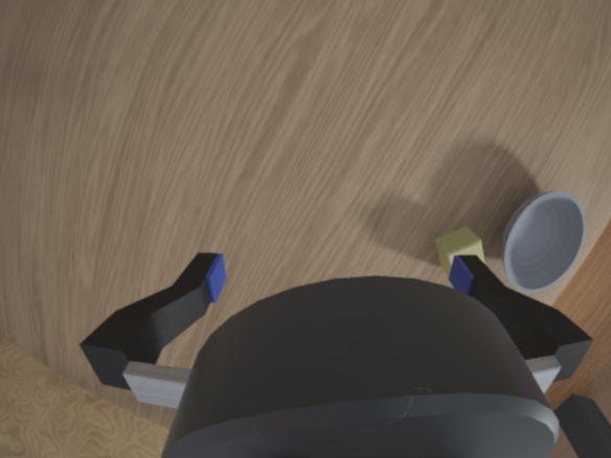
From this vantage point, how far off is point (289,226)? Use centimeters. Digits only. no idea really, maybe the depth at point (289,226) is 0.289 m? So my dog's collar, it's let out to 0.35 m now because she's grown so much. 23
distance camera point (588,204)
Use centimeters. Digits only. 21.6
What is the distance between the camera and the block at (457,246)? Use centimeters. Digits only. 20.9
